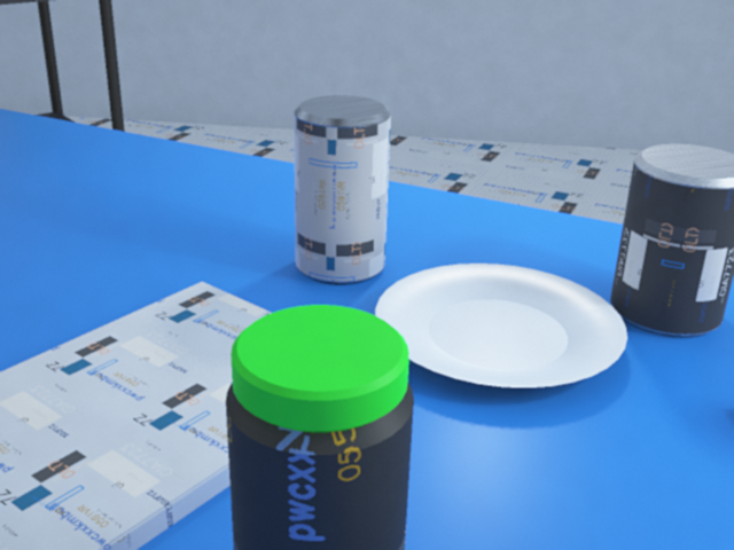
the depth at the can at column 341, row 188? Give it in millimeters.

587 mm

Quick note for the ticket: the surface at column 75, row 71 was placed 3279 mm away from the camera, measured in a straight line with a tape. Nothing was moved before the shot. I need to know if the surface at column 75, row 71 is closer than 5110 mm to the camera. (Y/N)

Y

